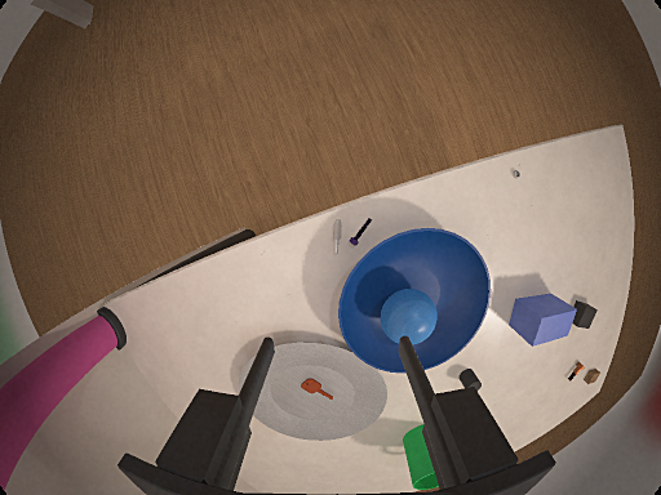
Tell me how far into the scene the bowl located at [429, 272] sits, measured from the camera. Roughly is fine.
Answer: Somewhere near 30 centimetres.
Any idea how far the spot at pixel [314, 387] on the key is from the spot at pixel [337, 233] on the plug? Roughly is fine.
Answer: That's roughly 24 centimetres.
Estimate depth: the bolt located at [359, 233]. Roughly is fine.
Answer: Around 29 centimetres.
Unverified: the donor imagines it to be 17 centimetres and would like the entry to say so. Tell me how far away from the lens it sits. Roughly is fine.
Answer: It's roughly 29 centimetres from the lens.
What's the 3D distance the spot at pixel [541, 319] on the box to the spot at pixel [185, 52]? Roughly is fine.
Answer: Estimated: 179 centimetres.
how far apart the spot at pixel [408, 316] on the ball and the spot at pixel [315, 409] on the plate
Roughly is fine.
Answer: They're about 25 centimetres apart.
